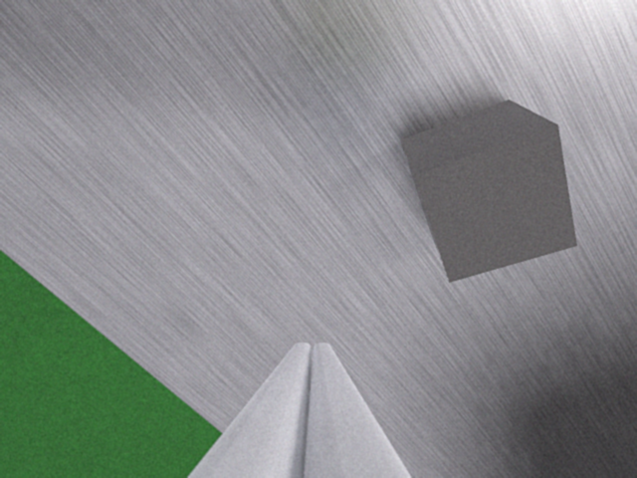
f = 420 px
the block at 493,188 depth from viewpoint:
131 millimeters.
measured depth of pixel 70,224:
197 millimeters.
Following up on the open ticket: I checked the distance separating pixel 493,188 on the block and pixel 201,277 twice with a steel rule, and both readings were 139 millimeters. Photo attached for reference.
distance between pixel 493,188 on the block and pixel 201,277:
139 millimeters.
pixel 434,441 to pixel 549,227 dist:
169 millimeters.
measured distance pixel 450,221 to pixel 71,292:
190 millimeters.
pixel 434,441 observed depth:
250 millimeters.
